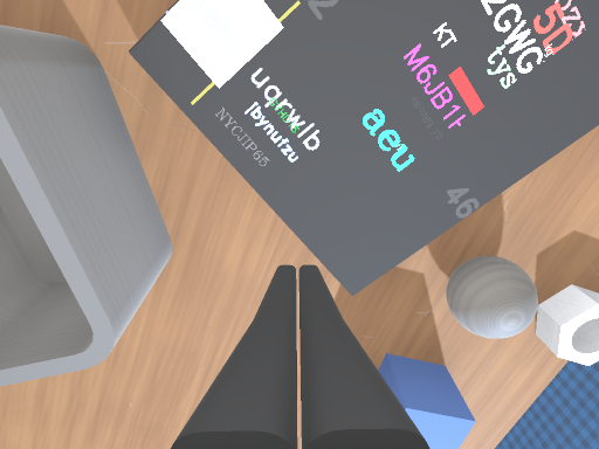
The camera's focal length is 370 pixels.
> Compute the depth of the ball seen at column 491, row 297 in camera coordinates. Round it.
Maybe 7 inches.
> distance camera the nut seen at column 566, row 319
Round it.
Depth: 8 inches.
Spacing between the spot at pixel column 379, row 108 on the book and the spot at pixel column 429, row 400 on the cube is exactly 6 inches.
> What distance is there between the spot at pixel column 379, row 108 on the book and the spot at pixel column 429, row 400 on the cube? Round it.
6 inches, going by the figure you gave.
